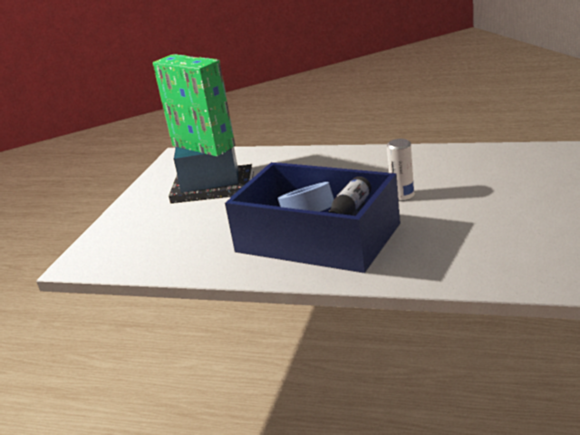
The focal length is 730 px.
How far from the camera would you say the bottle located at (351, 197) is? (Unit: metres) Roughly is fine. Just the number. 1.5
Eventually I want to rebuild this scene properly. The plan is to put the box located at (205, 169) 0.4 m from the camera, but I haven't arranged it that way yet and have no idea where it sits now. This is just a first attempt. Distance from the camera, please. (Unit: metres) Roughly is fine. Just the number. 1.8
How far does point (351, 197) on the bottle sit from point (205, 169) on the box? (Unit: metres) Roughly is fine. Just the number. 0.5
